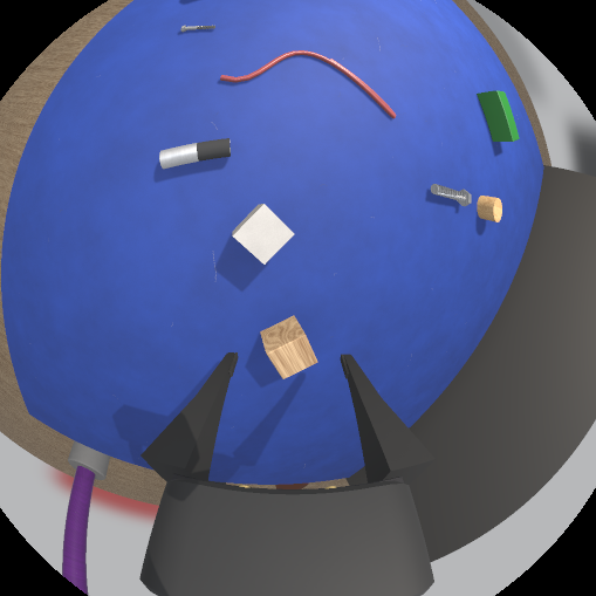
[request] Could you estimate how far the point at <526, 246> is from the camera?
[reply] 323mm
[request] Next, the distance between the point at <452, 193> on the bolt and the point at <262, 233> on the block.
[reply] 215mm
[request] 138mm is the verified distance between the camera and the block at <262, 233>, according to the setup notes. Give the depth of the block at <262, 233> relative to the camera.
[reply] 138mm
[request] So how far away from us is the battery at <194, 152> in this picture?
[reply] 115mm
